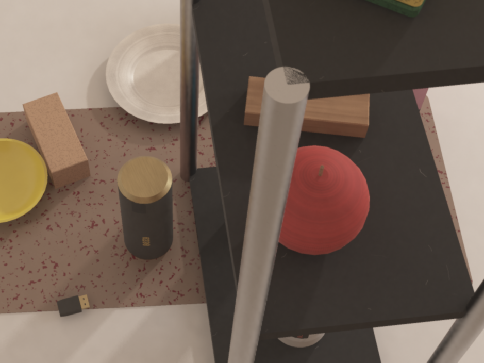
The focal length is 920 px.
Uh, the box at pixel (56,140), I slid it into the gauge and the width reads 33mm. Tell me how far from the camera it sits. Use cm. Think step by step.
True size ≈ 3.3 cm (given)
Endpoints: (38, 147), (75, 132)
Size in pixels = √((75 − 38)² + (147 − 132)²) = 40 px
Depth = focal length × true size ÷ size in pixels = 920 × 3.3 ÷ 40 = 75.9 cm
